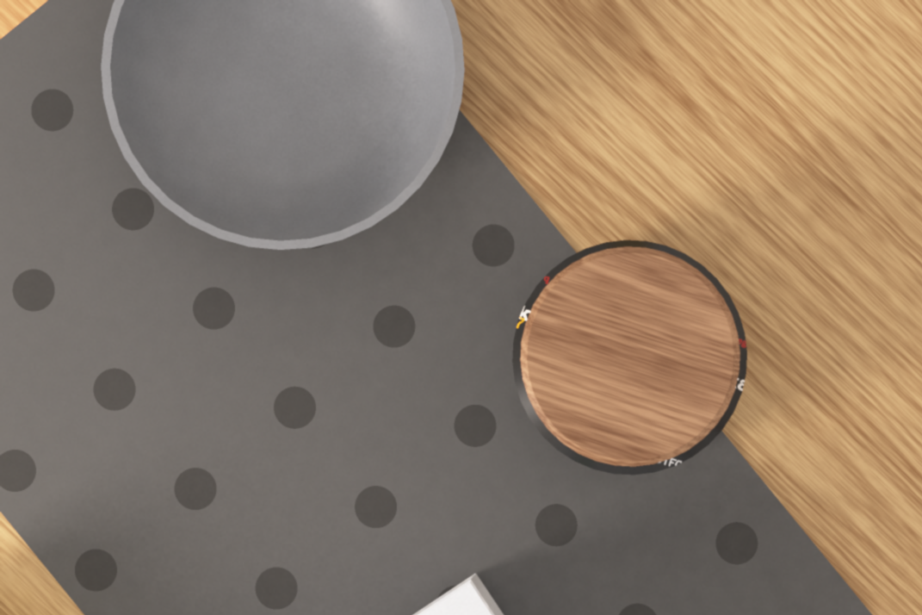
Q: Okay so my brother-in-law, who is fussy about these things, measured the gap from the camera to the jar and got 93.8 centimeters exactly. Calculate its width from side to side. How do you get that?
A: Distance ~ 93.8 cm (from the question)
Endpoints: (525, 409), (734, 304)
Size in pixels = sqrt((734 - 525)**2 + (409 - 304)**2) = 234 px
Focal length ~ 3770 px
True size = distance * size in pixels / focal length = 93.8 * 234 / 3770 = 5.8 cm
